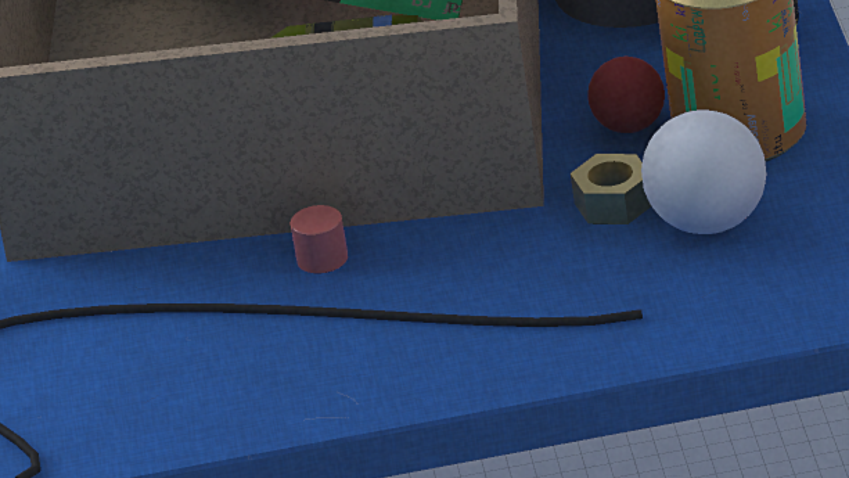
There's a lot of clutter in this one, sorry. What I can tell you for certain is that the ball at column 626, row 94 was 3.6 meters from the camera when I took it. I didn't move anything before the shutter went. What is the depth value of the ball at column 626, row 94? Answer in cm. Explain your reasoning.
Distance from the camera = 360.0 cm (from the question)
So the depth is 360.0 cm.
